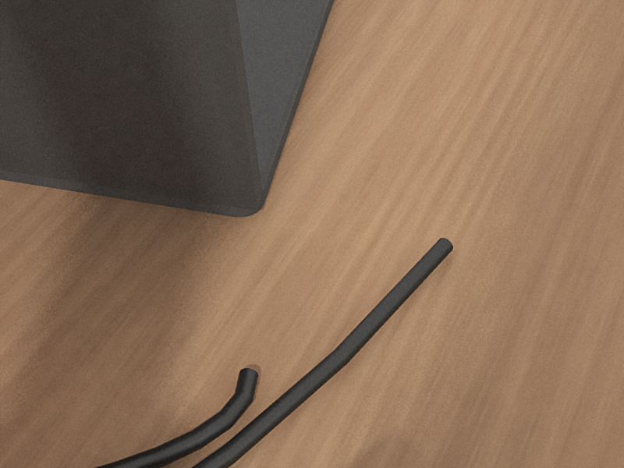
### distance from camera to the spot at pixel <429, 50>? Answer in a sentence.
It's roughly 46.4 cm from the lens.

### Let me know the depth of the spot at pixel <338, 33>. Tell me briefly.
47.2 cm.

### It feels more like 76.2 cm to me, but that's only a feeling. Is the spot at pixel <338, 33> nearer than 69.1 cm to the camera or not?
yes

